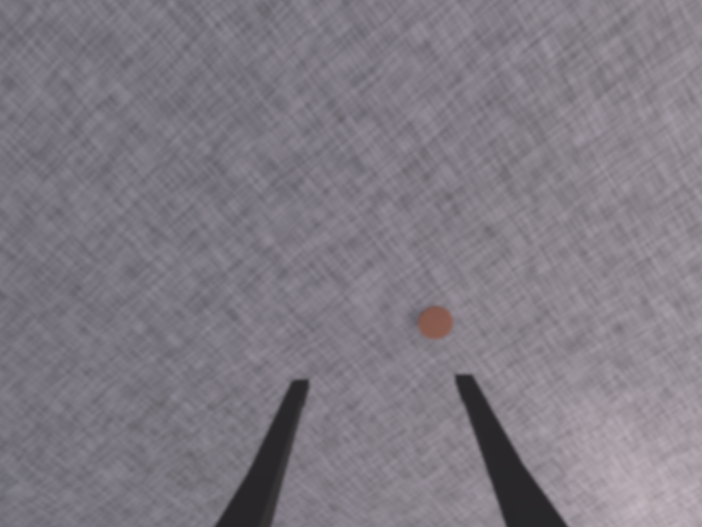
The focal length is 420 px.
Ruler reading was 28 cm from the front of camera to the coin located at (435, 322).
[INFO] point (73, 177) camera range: 26.7 cm
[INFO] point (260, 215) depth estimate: 26.8 cm
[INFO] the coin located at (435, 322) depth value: 28 cm
